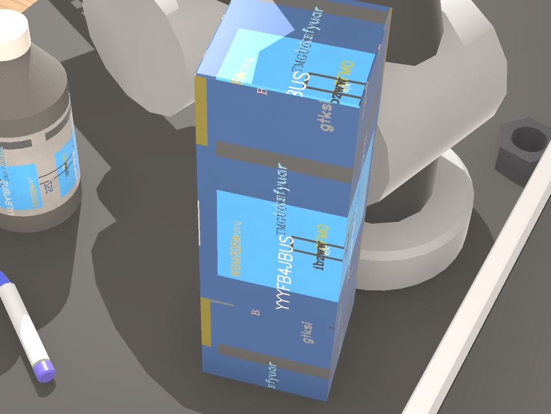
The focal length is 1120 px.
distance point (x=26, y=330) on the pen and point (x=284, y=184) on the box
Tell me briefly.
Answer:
About 20.9 centimetres apart.
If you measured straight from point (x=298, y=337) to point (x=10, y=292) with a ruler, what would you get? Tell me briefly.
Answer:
They're about 18 centimetres apart.
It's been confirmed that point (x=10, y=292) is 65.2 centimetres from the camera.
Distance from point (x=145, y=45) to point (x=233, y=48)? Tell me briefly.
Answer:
It comes to 16.1 centimetres.
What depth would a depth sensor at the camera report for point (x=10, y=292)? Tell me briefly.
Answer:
65.2 centimetres.
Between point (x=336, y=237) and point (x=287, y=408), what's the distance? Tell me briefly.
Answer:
I get 13.7 centimetres.
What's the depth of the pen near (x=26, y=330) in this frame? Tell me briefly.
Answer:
The depth is 63.3 centimetres.
